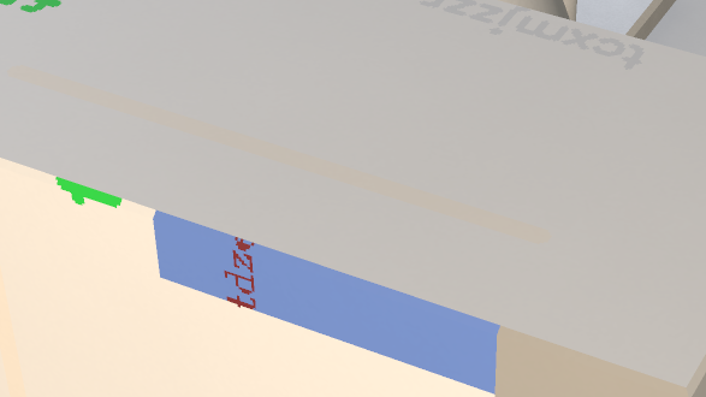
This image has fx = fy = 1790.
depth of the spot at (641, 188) 21.3 cm
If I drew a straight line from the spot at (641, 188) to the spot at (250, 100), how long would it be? 5.1 cm
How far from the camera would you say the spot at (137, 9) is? 24.7 cm
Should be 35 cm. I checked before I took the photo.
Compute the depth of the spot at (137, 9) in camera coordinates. 35 cm
